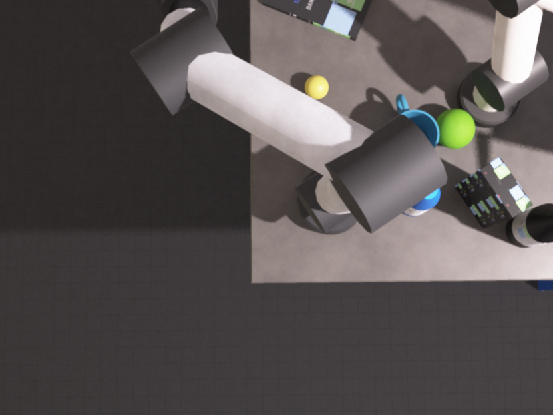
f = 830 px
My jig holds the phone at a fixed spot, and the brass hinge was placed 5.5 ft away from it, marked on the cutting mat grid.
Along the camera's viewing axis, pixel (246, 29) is 7.9 ft out.
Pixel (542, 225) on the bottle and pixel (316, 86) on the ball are 1.4 ft apart.
